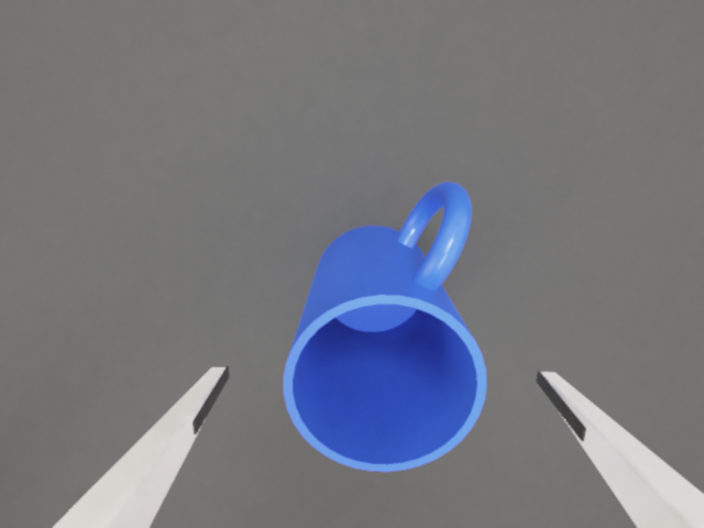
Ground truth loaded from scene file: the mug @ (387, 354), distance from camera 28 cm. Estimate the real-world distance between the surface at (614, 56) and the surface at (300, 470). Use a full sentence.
Between the surface at (614, 56) and the surface at (300, 470), the distance is 40 cm.
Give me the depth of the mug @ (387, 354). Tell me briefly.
The camera depth at the mug @ (387, 354) is 28 cm.
